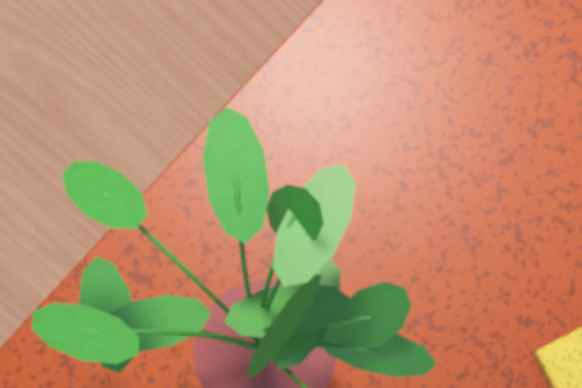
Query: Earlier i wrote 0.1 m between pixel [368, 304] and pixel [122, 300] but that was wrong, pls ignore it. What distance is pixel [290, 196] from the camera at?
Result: Roughly 1.23 m.
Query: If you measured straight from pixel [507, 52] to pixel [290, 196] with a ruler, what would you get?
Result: 0.49 m or so.
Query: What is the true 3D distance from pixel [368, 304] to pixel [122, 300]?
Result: Around 0.23 m, point to point.
